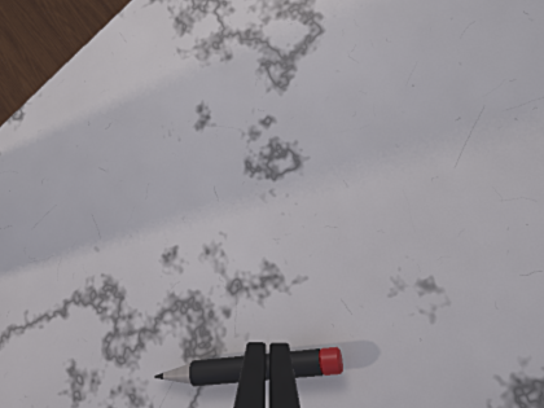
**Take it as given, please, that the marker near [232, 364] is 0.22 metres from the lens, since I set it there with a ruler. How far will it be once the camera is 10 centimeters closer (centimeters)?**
12 centimeters

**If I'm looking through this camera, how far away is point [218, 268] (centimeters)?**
23.7 centimeters

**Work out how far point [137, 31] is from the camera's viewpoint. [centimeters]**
26.4 centimeters

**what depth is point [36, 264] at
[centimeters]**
26.1 centimeters

